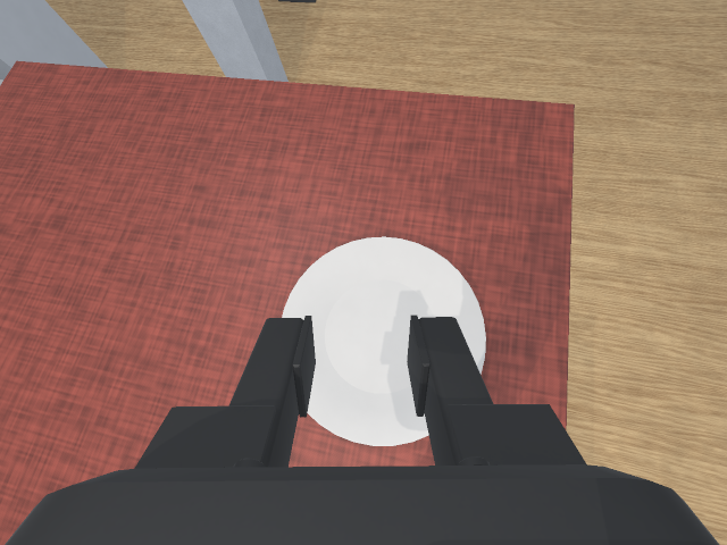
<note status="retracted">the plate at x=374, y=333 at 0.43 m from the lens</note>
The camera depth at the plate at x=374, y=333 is 0.39 m.
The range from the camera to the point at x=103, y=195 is 0.49 m.
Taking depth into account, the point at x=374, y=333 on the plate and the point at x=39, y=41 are 1.91 m apart.
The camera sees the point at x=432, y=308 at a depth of 0.39 m.
